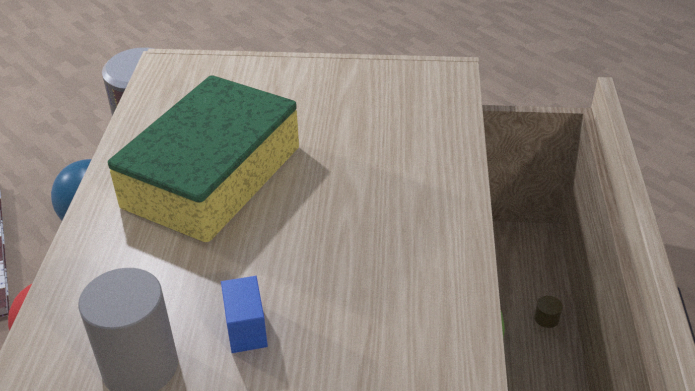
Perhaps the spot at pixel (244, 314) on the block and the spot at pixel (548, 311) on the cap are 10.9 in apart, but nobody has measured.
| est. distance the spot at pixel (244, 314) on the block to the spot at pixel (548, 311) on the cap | 12.1 in |
